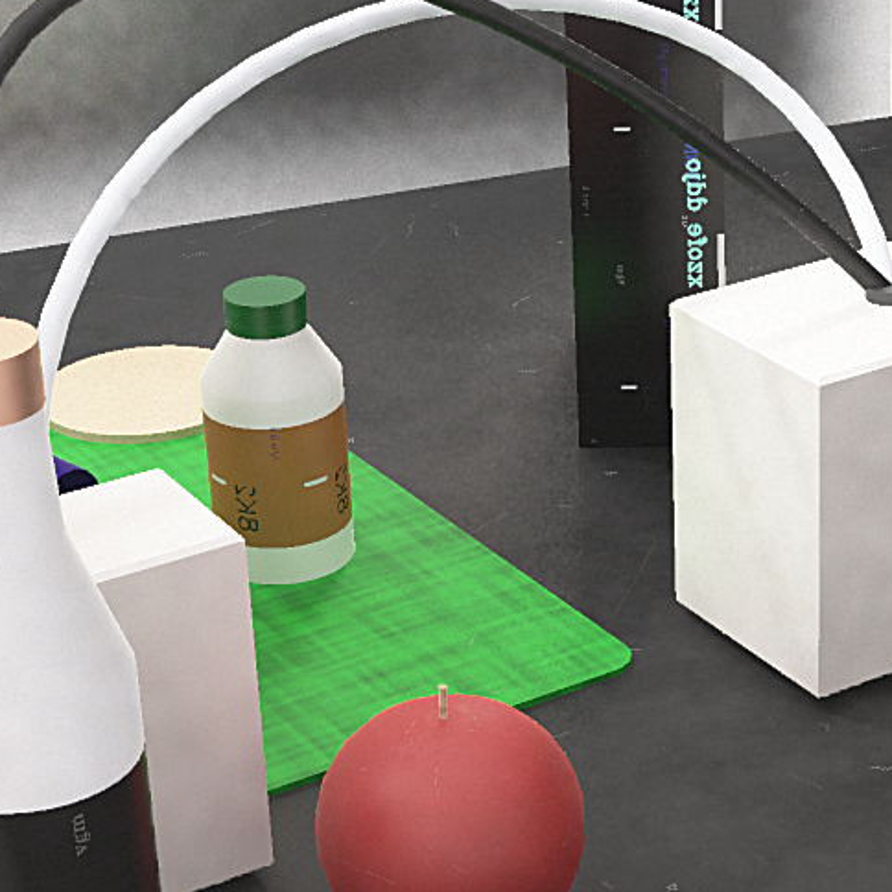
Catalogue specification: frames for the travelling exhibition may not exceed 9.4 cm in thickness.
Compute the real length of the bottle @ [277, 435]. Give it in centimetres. 11 cm
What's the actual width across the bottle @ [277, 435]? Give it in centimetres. 5 cm
